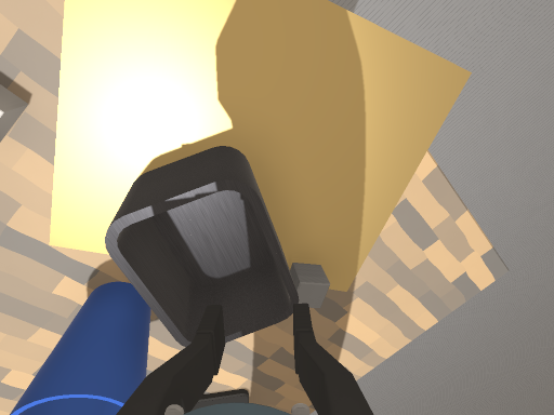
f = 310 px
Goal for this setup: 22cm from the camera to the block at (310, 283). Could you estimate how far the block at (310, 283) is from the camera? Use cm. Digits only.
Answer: 27.9
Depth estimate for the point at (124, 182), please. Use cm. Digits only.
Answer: 23.4
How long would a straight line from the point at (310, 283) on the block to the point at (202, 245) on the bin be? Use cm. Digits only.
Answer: 10.3
